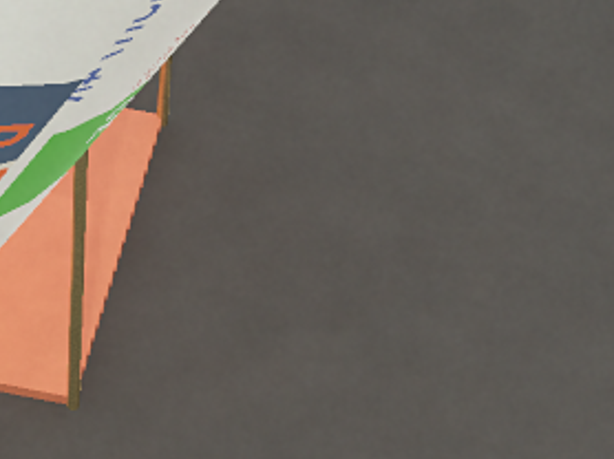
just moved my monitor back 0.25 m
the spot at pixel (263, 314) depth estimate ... 1.745 m
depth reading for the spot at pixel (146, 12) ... 0.265 m
